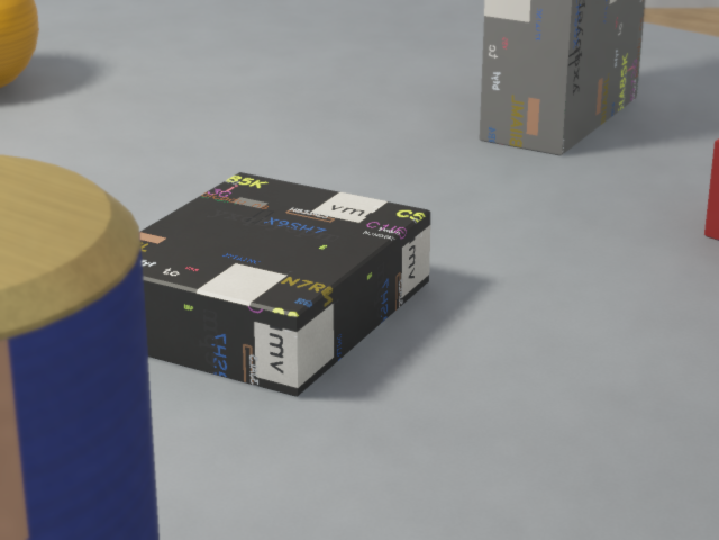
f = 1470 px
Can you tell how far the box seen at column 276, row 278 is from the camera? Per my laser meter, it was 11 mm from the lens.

11 mm can't be right. It looks like about 421 mm.

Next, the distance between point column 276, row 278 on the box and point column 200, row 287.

approx. 22 mm

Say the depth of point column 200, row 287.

approx. 415 mm

